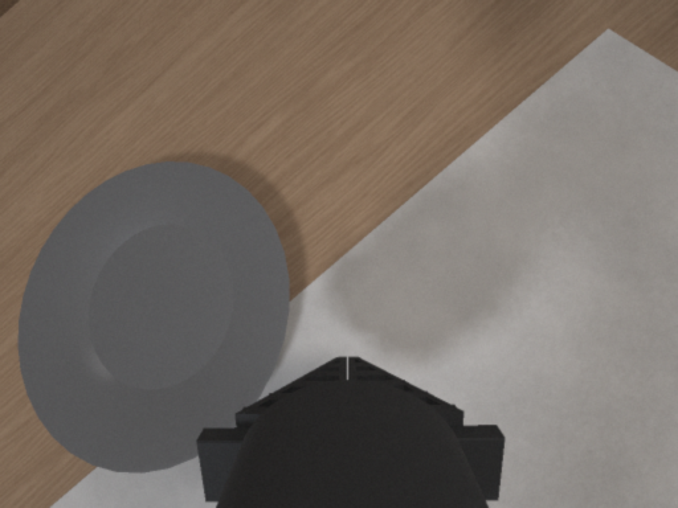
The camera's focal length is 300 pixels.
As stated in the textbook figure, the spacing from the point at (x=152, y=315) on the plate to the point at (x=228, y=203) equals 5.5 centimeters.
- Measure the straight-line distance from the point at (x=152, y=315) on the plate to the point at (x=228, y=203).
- 5.5 centimeters
